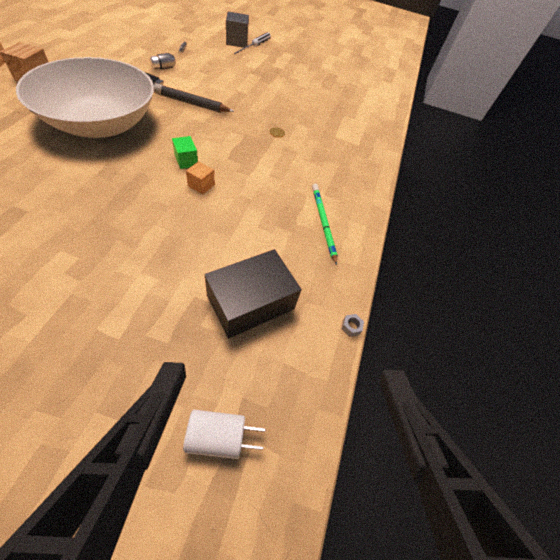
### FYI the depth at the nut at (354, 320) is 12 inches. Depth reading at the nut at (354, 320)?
12 inches

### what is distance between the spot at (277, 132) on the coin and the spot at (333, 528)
34 inches

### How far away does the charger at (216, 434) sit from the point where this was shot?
8.7 inches

